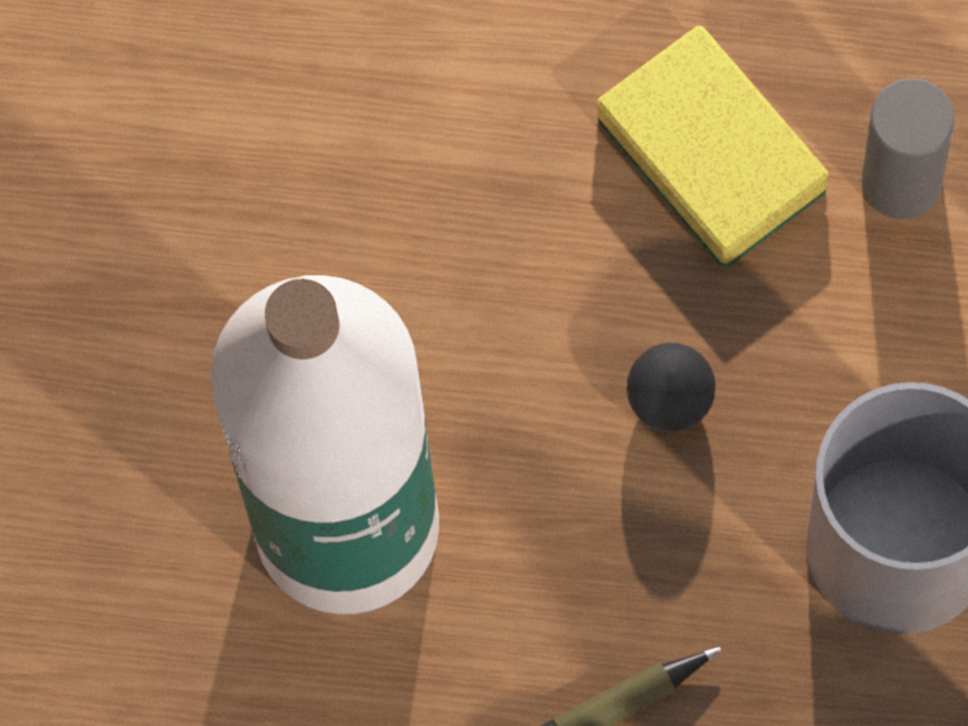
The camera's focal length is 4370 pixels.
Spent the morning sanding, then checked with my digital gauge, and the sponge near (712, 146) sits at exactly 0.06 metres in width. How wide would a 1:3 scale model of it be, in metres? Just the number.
0.02

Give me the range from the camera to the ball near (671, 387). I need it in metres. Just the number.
1.78

